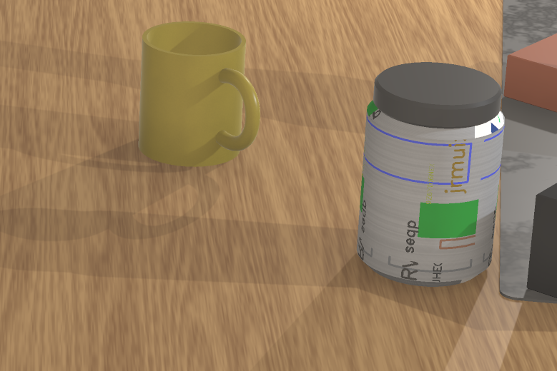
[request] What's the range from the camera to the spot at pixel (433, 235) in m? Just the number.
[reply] 1.46
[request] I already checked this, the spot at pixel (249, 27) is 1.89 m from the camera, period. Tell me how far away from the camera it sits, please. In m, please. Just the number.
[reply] 1.89
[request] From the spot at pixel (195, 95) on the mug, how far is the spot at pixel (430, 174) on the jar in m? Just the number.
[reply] 0.23
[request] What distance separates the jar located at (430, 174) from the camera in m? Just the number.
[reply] 1.44
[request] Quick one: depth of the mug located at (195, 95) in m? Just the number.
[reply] 1.61
